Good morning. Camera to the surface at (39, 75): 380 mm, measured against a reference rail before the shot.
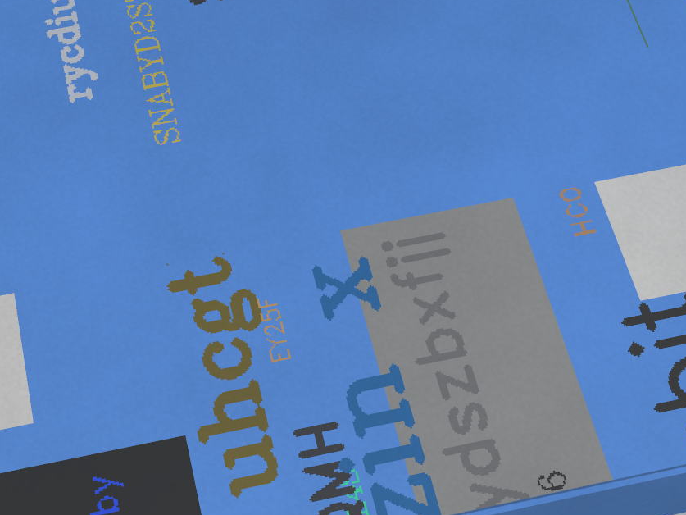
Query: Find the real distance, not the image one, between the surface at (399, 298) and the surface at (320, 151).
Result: 43 mm
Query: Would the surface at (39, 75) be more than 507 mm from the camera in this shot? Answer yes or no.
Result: No.
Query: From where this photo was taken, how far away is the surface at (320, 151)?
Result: Depth: 370 mm.
